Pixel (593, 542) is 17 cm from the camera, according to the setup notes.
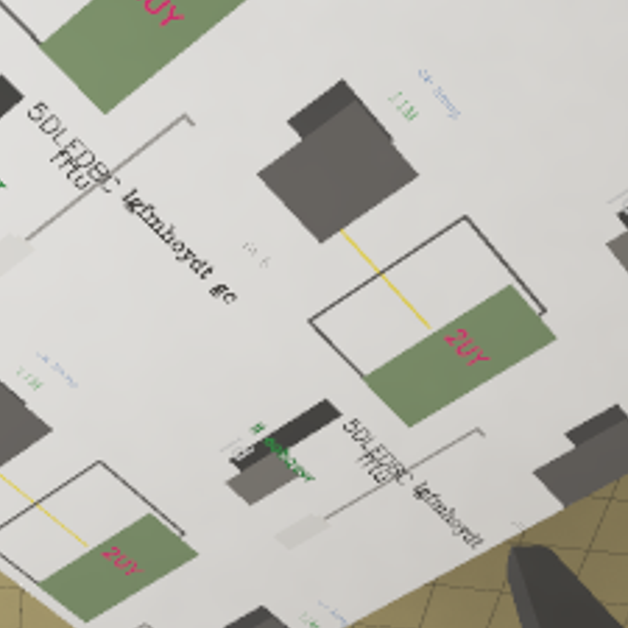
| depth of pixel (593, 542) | 17 cm. |
